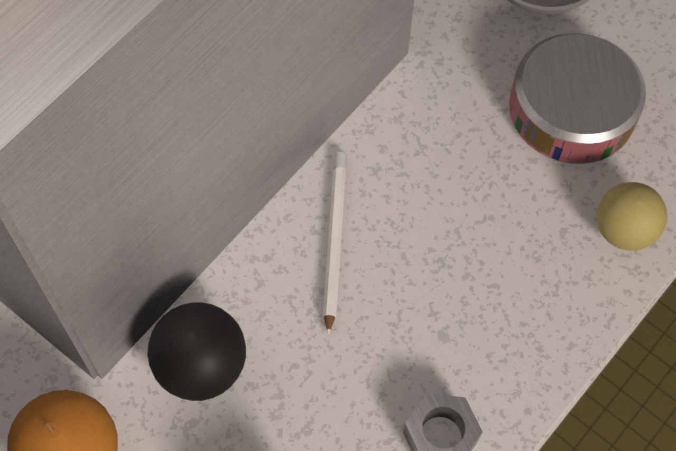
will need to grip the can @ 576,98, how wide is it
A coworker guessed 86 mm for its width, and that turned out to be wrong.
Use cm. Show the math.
Distance from the camera ≈ 72.4 cm
Edges: (515, 76), (637, 120)
Size in pixels = √((637 - 515)² + (120 - 76)²) = 130 px
Focal length ≈ 1120 px
Real size = distance from the camera × size in pixels / focal length = 72.4 × 130 / 1120 = 8.4 cm
